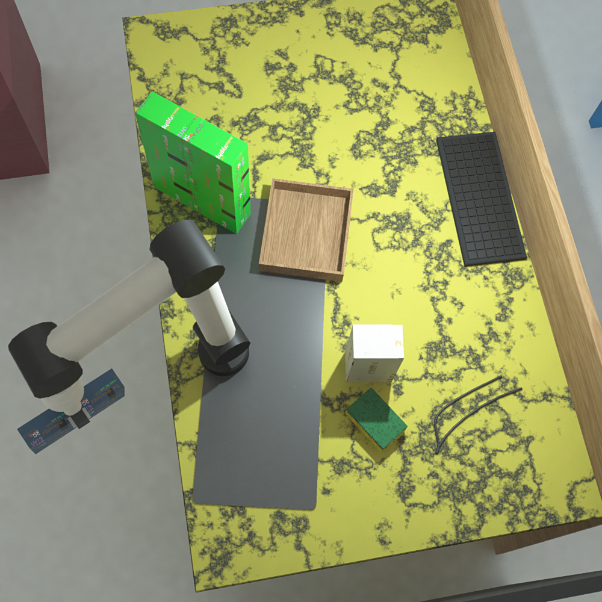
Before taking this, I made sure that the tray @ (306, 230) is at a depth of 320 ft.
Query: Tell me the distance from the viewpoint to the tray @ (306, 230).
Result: That 320 ft doesn't fit this picture. I'd estimate 5.8 ft.
